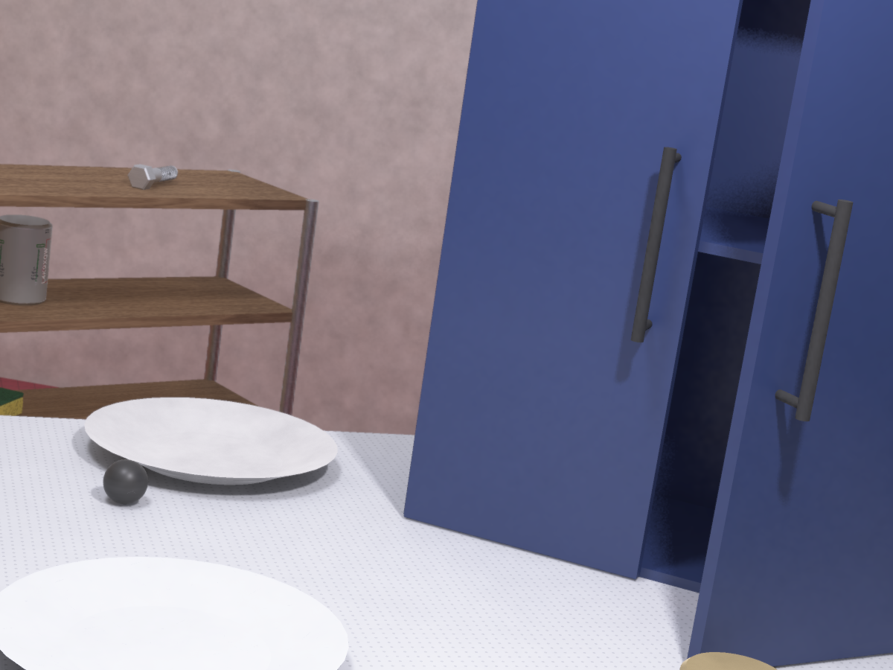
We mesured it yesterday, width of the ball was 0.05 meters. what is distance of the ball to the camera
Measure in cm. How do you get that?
Real size ≈ 5.0 cm (given)
Edge pixels: (103, 481), (147, 481)
Size in pixels = 147 − 103 = 44 px
Focal length ≈ 1710 px
Distance = focal length × real size / size in pixels = 1710 × 5.0 / 44 = 194.3 cm
